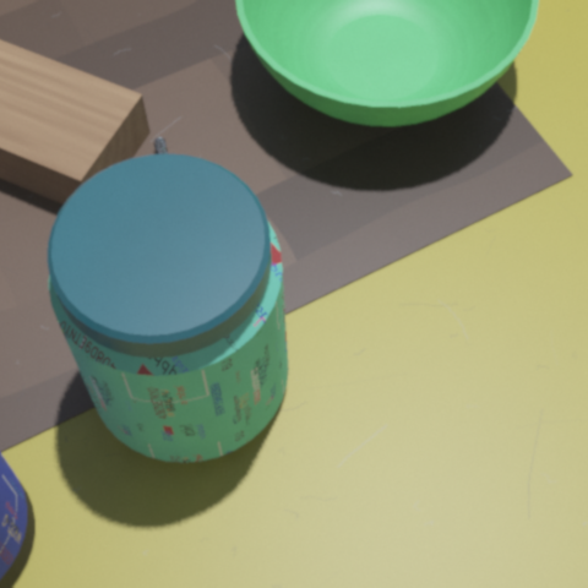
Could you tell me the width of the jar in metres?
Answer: 0.082 metres
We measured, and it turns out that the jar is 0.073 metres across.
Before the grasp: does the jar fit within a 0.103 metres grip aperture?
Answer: yep
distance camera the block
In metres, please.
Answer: 0.464 metres
